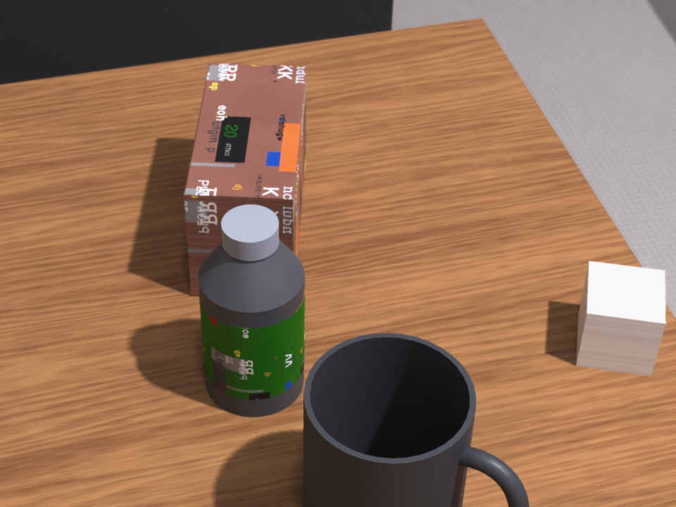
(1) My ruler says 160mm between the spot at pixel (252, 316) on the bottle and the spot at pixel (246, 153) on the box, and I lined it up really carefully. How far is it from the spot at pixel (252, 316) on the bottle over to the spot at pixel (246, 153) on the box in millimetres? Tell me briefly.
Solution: It comes to 160mm.
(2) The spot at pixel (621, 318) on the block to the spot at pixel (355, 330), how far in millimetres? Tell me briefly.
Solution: Straight line: 189mm.
